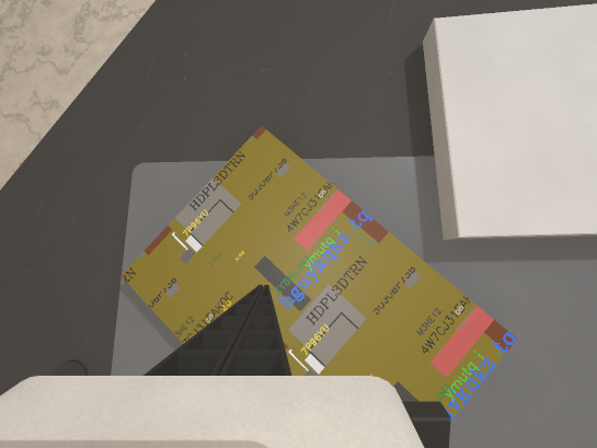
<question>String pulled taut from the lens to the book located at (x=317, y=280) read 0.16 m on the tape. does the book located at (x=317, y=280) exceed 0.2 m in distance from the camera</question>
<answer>nope</answer>
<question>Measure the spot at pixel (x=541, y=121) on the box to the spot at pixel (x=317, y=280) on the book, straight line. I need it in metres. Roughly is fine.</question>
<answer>0.17 m</answer>
